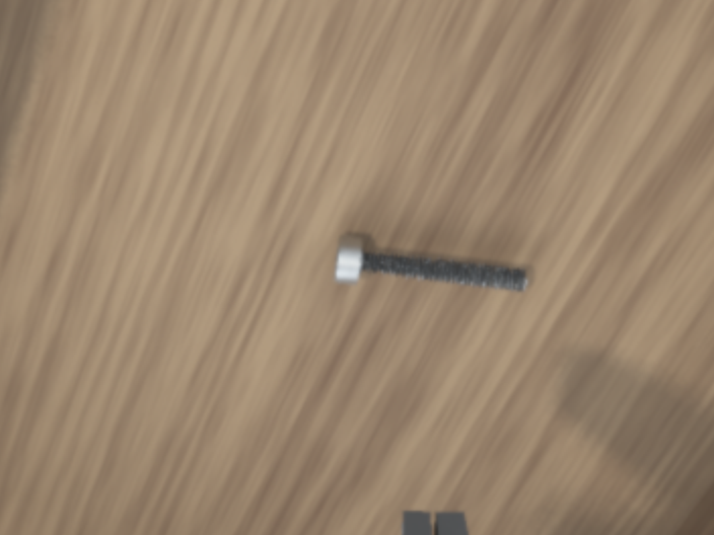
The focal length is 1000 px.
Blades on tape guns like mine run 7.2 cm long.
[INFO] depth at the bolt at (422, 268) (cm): 23.2
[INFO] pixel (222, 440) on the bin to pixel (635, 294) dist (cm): 11.2
